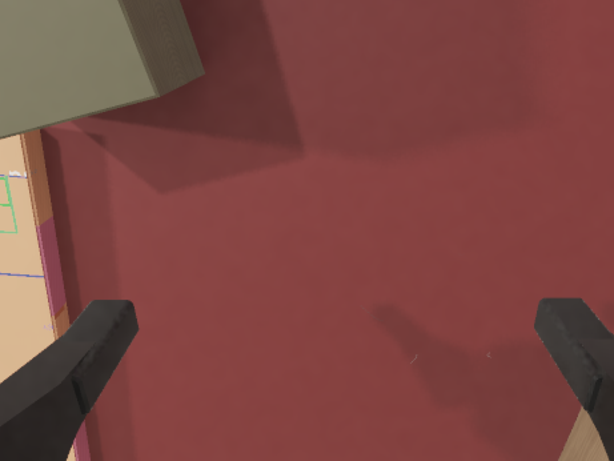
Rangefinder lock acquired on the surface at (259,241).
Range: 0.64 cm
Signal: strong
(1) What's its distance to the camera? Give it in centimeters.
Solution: It looks closer to 21.4 cm, so I'd double-check that 0.64 cm.
